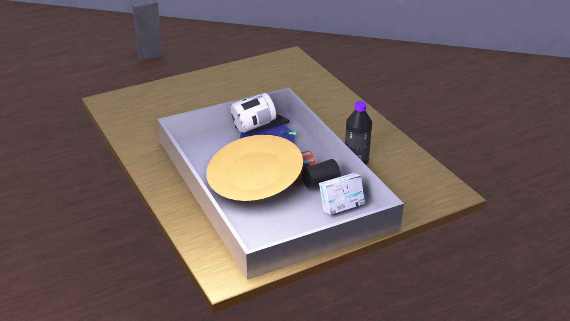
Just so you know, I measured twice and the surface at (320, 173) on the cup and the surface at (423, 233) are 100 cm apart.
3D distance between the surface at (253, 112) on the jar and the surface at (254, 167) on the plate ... 14 cm
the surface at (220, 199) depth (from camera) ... 142 cm
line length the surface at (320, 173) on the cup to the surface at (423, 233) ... 100 cm
